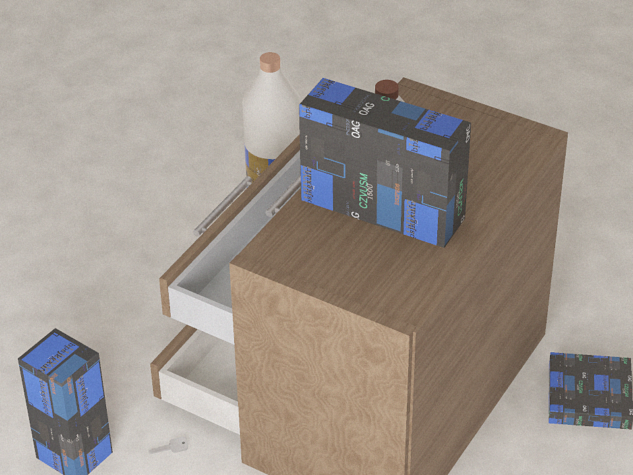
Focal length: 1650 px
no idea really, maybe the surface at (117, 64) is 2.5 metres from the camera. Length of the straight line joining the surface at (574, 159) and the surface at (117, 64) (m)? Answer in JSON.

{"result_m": 0.84}

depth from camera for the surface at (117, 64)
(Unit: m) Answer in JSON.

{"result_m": 2.96}

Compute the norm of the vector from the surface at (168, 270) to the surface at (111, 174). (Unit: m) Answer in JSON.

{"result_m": 0.6}

